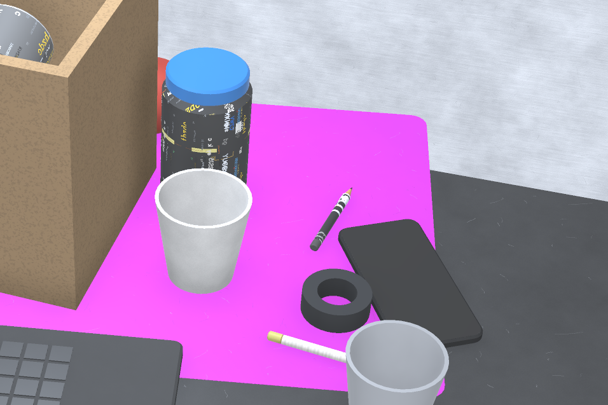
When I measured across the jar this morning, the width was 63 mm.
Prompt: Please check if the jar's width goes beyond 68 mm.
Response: no

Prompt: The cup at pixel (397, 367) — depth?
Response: about 886 mm

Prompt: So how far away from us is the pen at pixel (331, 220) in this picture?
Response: about 1042 mm

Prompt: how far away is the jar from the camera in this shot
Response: about 981 mm

